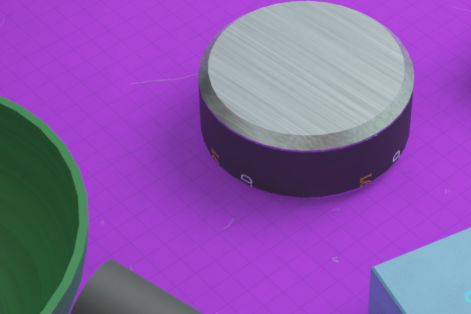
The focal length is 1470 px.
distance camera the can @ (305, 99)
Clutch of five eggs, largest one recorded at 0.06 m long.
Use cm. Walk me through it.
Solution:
Physical span ≈ 8.2 cm
Endpoints: (199, 100), (412, 100)
Span in pixels = 412 - 199 = 213 px
Distance = focal length × physical span / span in pixels = 1470 × 8.2 / 213 = 56.6 cm
